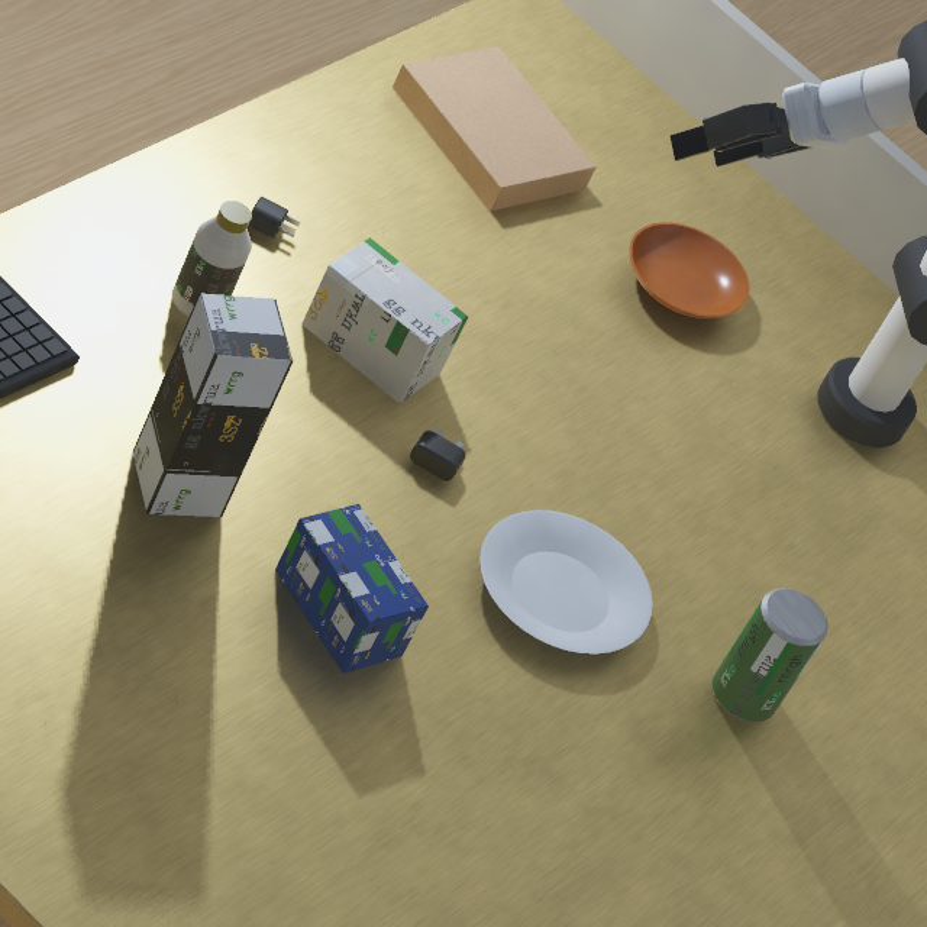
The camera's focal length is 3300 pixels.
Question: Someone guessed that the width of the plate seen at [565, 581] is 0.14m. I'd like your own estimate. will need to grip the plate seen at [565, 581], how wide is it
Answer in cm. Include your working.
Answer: Distance from the camera ≈ 303.2 cm
Edge pixels: (483, 540), (648, 622)
Apparent size = √((648 - 483)² + (622 - 540)²) = 184 px
True size = distance from the camera · apparent size / focal length = 303.2 · 184 / 3300 = 16.9 cm
